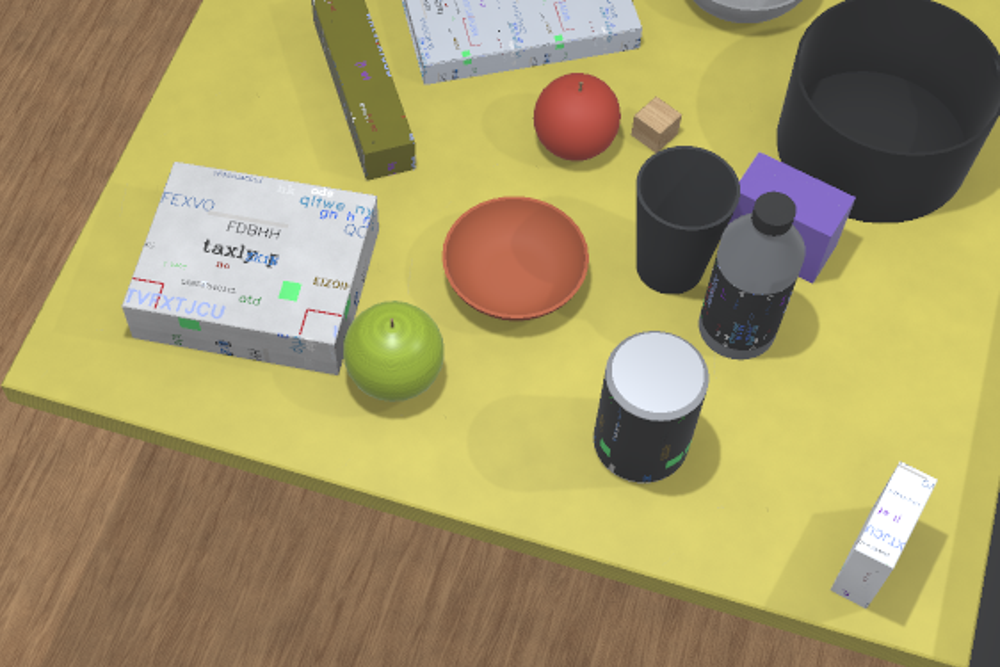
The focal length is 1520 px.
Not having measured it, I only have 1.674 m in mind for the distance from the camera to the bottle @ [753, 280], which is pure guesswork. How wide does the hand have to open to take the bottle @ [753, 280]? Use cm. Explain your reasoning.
Depth: about 113.7 cm
Endpoints: (716, 262), (792, 287)
Size in the image = sqrt((792 - 716)^2 + (287 - 262)^2) = 80 px
True size = depth * size in the image / focal length = 113.7 * 80 / 1520 = 6.0 cm
